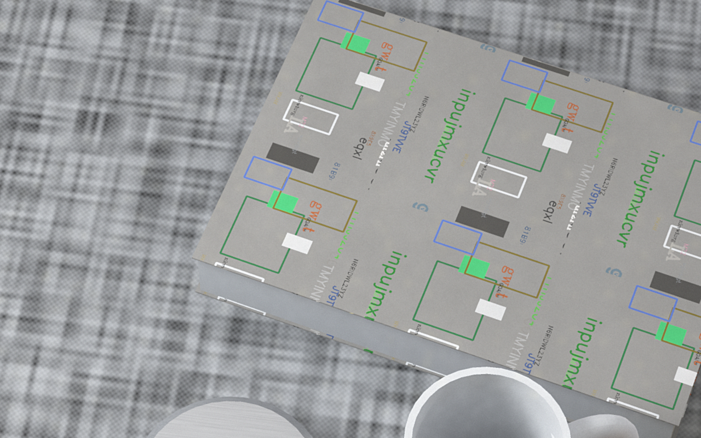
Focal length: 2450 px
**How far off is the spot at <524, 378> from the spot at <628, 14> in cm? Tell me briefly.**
I get 28.1cm.

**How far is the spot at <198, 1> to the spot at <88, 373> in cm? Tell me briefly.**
They're about 20.5cm apart.

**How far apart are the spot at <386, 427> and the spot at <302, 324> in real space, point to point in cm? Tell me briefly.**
roughly 6.3cm

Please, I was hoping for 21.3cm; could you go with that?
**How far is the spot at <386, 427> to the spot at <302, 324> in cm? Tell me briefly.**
About 6.3cm apart.

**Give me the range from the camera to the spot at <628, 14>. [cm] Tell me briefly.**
Its depth is about 119.4cm.

